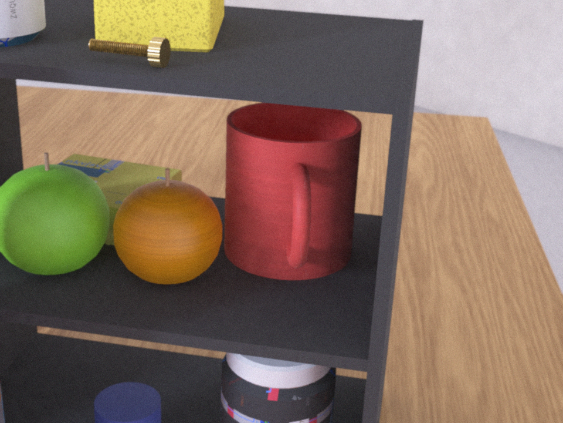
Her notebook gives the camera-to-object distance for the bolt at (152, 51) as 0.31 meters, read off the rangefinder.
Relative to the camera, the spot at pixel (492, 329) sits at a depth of 0.573 meters.
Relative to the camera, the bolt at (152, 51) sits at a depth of 0.31 meters.
